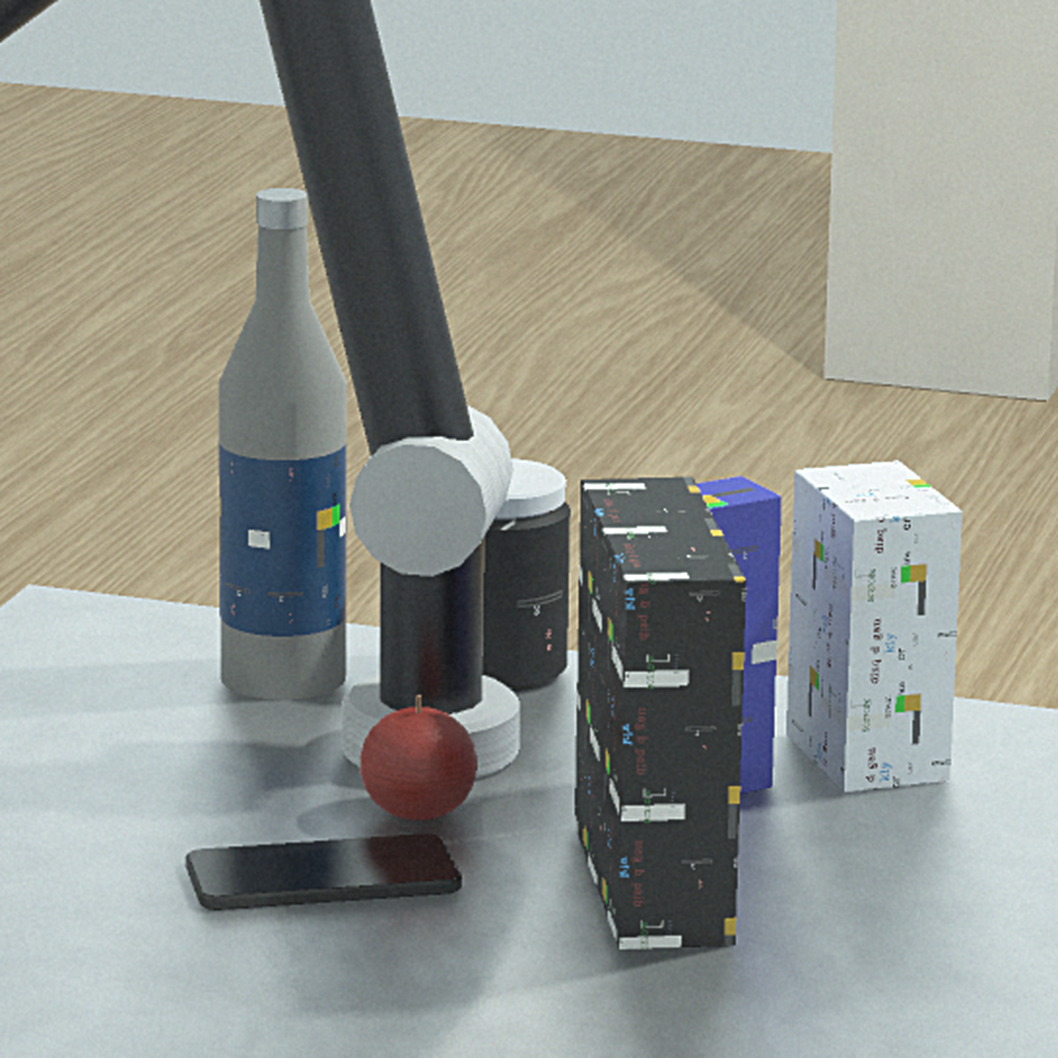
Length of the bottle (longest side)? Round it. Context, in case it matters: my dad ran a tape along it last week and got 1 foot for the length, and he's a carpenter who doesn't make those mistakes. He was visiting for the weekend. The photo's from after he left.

1 foot

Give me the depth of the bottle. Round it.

9 feet

